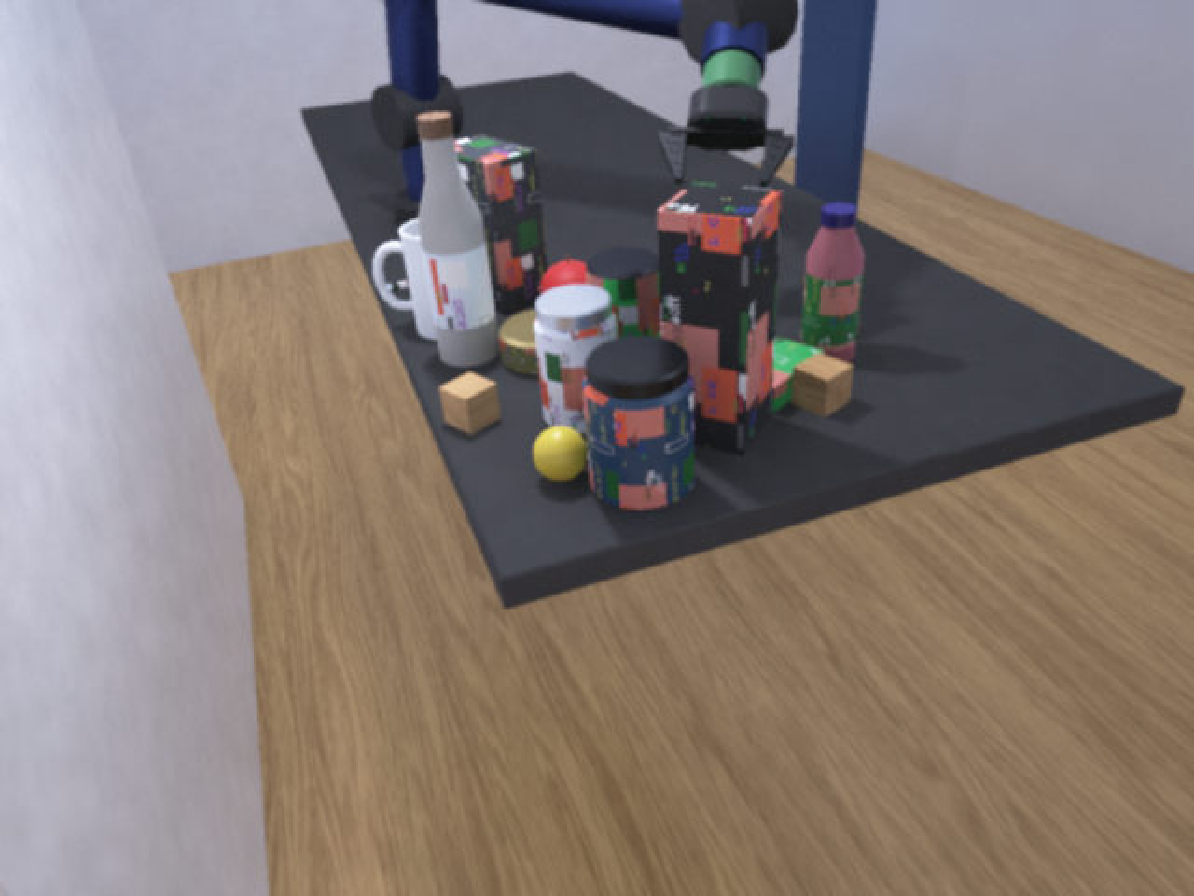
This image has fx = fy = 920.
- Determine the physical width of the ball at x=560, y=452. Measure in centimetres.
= 4
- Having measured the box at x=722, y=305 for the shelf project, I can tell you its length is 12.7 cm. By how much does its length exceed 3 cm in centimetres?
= 9.7
